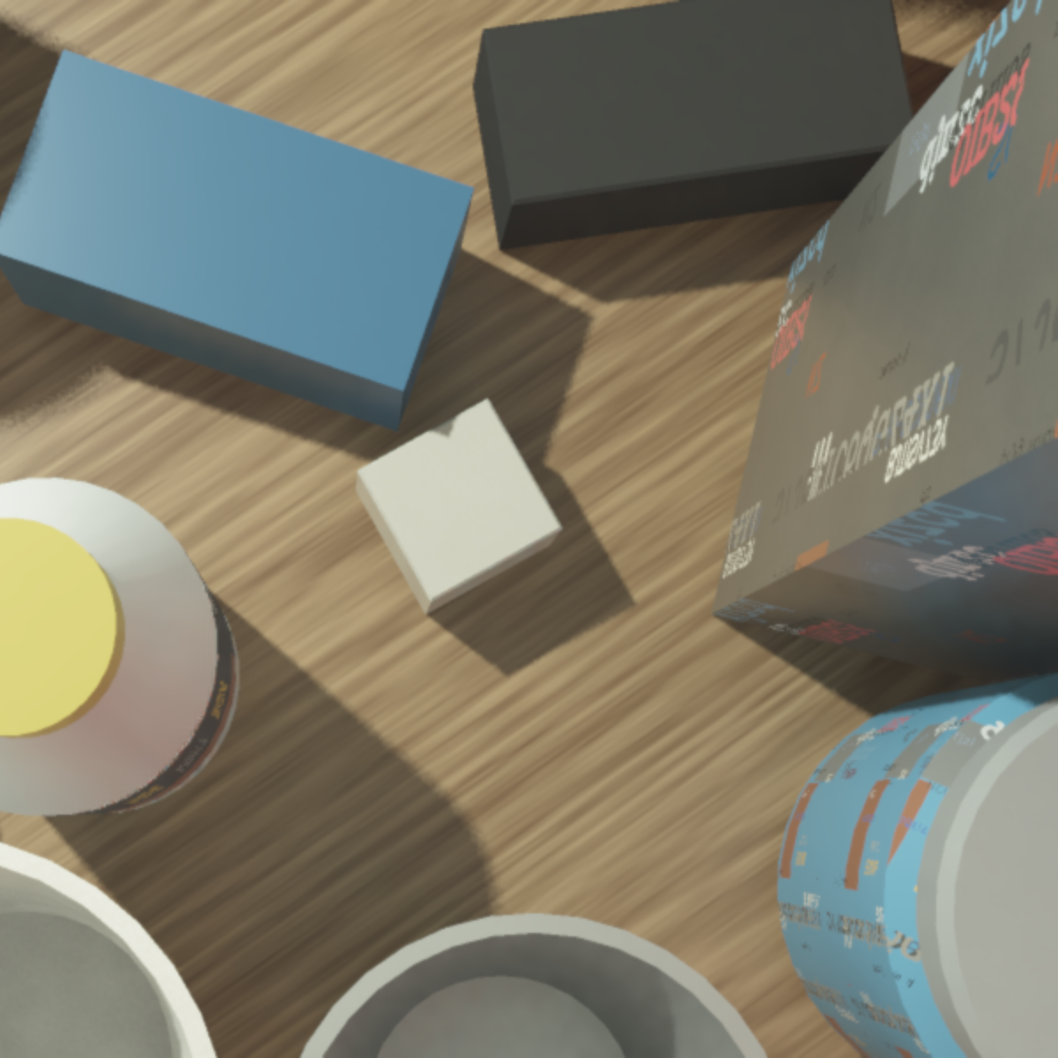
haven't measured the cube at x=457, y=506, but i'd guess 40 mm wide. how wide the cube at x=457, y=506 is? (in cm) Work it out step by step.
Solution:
Depth: about 39.7 cm
Edge pixels: (386, 545), (526, 467)
Apparent span = sqrt((526 - 386)^2 + (545 - 467)^2) = 160 px
Focal length: about 2170 px
Physical span = depth * apparent span / focal length = 39.7 * 160 / 2170 = 2.9 cm
